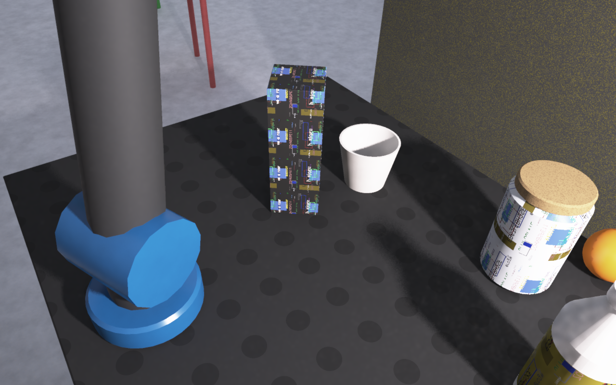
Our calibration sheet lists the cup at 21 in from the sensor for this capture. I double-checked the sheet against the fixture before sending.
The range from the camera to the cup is 21 in.
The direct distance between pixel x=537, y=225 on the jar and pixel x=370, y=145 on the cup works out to 8.7 in.
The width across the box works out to 2 in.
